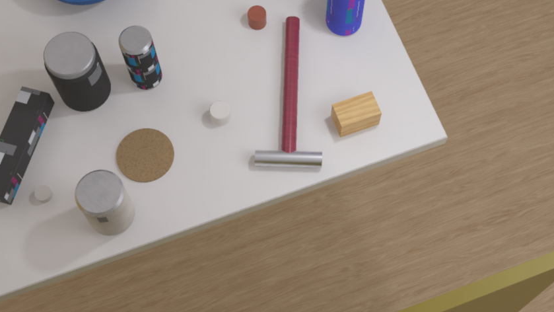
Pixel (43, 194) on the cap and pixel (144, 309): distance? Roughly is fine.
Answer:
Roughly 3 ft in a straight line.
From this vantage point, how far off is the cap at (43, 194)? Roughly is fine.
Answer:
That's 5 ft.
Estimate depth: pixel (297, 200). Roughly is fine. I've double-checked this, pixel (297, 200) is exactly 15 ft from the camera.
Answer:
It's 15 ft away.
